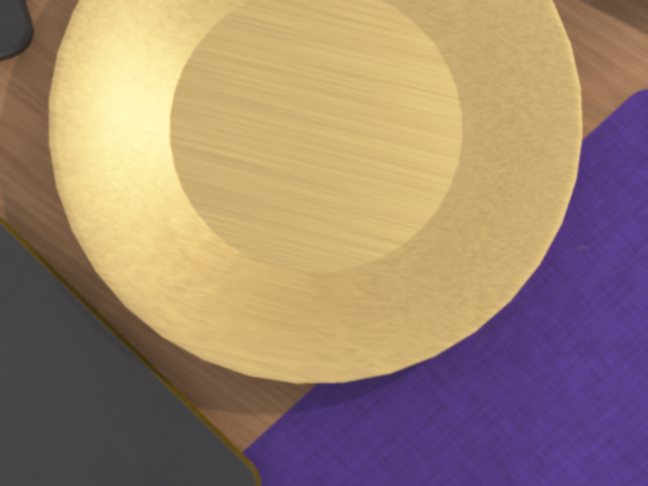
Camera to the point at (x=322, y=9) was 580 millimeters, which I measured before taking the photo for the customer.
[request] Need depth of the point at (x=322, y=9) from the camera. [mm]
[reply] 580 millimeters
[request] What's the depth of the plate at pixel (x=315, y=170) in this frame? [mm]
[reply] 571 millimeters
